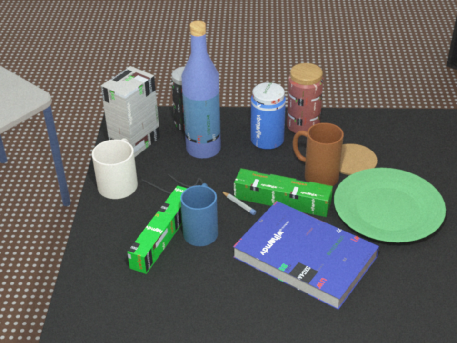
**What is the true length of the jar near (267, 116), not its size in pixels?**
0.14 metres

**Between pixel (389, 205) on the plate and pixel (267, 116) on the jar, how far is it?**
0.31 metres

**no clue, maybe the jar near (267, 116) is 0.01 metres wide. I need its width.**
0.07 metres

